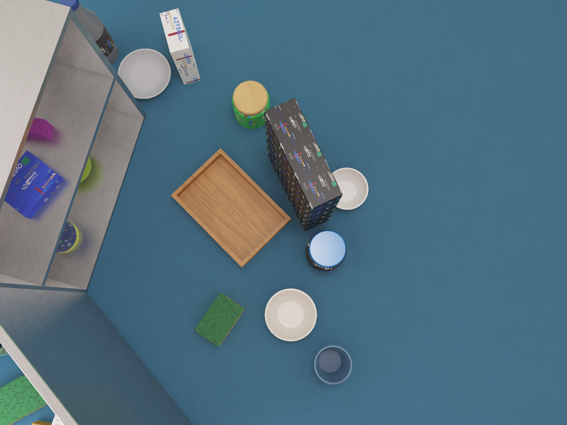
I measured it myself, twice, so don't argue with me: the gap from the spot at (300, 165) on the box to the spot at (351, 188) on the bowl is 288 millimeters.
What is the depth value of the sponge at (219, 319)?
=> 1082 millimeters.
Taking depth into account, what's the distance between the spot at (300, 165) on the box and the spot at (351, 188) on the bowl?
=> 288 millimeters.
